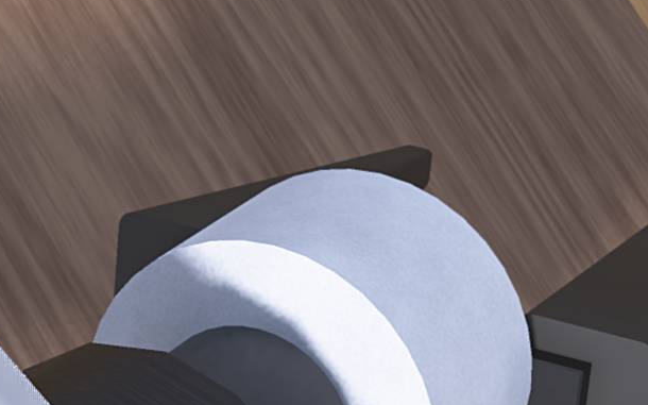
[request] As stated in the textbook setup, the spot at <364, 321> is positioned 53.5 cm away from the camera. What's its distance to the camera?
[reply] 53.5 cm
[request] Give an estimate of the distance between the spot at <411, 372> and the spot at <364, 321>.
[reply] about 1.3 cm
